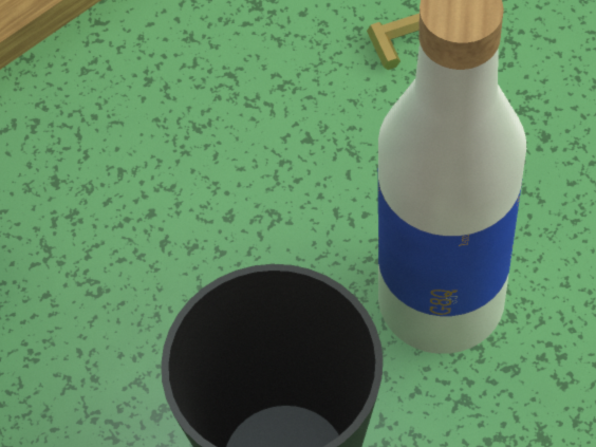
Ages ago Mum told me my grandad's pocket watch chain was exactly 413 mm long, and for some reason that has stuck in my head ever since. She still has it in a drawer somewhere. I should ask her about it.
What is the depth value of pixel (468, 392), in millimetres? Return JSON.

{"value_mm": 800}

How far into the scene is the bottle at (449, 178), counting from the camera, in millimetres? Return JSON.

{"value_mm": 678}

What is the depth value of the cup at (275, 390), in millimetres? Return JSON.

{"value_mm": 784}

